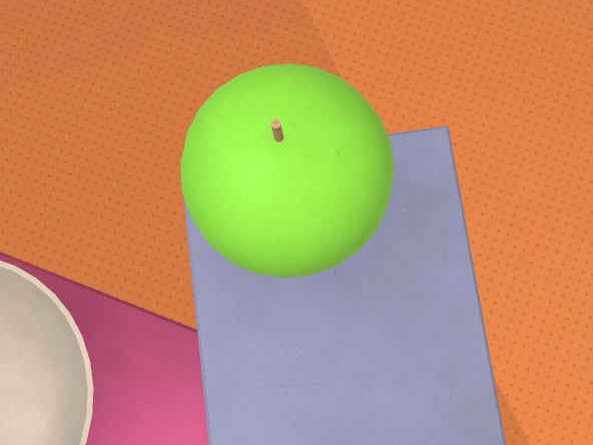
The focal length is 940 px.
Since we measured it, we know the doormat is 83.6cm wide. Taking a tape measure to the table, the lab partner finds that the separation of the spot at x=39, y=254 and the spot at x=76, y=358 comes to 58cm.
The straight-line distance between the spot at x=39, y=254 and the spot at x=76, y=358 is 58cm.
